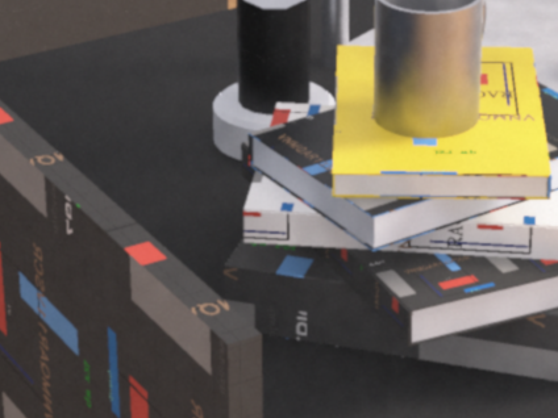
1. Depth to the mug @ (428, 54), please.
Maybe 4.4 feet.
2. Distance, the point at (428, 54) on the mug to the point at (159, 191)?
Looks like 1.1 feet.
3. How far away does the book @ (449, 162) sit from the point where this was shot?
Its depth is about 4.4 feet.
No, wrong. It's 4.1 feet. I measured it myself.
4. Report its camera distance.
It's 4.1 feet, as stated.
